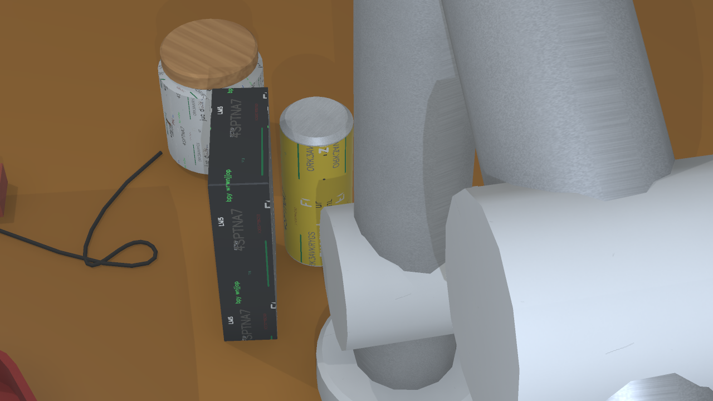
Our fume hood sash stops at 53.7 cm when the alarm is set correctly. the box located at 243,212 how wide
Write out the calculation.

Depth ≈ 75.0 cm
Edges: (211, 215), (274, 212)
Apparent span = √((274 - 211)² + (215 - 212)²) = 63 px
Focal length ≈ 1150 px
Real span = depth × apparent span / focal length = 75.0 × 63 / 1150 = 4.1 cm
